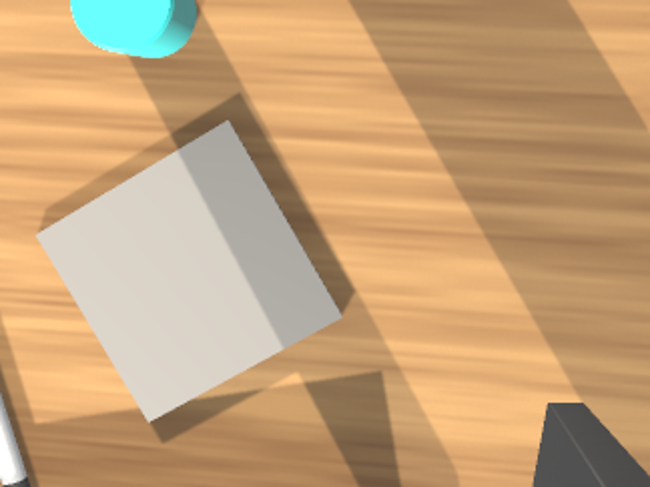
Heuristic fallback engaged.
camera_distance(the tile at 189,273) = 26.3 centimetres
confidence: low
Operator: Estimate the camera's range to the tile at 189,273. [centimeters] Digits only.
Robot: 32.1
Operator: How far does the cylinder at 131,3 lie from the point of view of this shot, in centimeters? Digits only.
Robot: 25.3
